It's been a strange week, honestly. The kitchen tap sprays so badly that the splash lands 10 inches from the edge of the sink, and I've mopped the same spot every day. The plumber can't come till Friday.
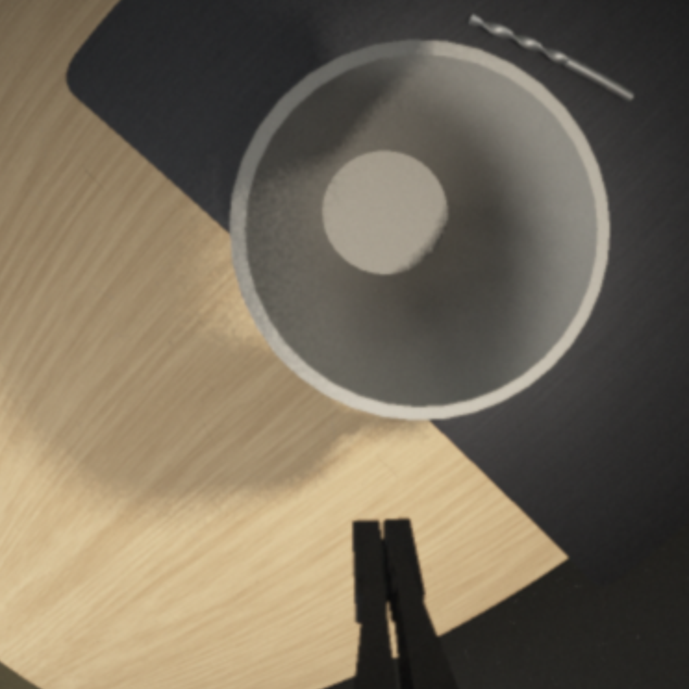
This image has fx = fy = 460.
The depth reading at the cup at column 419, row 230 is 6.8 inches.
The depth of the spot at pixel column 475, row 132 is 4.3 inches.
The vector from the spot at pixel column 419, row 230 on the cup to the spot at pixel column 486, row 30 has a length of 3.6 inches.
